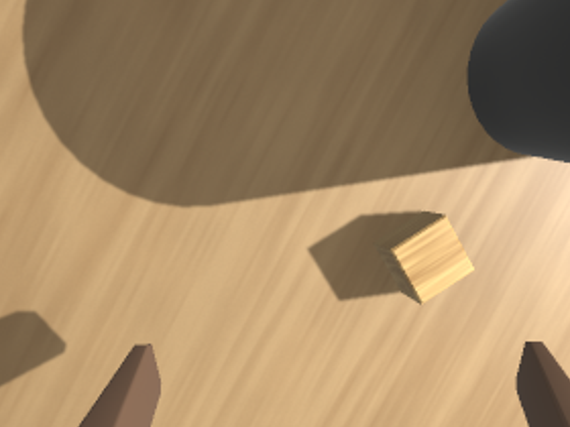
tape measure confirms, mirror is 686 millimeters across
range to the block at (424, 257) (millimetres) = 189
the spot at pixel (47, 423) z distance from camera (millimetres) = 199
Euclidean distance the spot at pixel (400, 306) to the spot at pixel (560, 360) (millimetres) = 71
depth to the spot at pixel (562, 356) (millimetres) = 222
